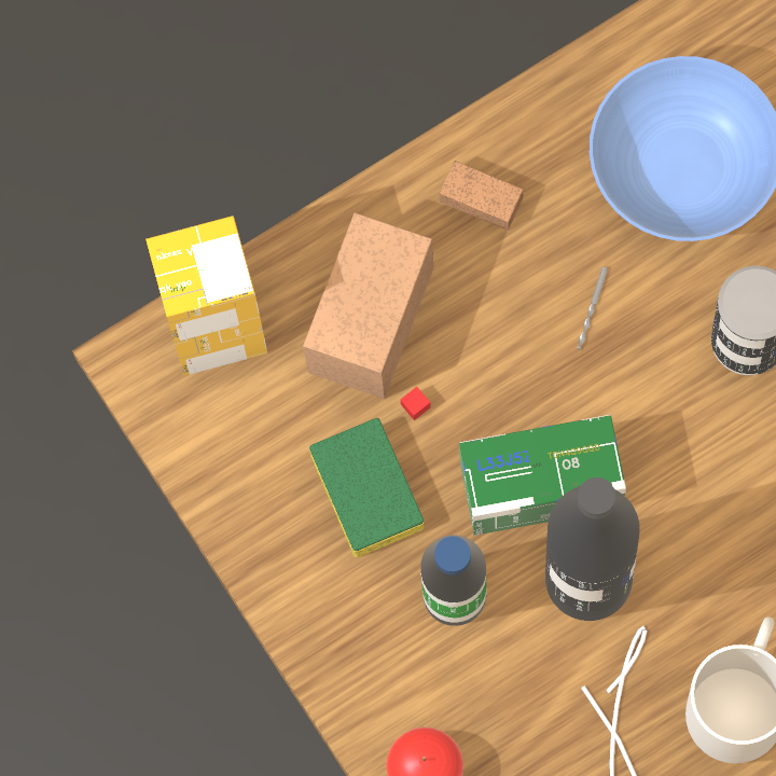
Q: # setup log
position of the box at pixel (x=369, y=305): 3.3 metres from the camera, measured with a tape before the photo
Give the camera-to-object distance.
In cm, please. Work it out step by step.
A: Distance: about 330.0 cm (as stated)
There's nothing to calculate: the depth is 330.0 cm.
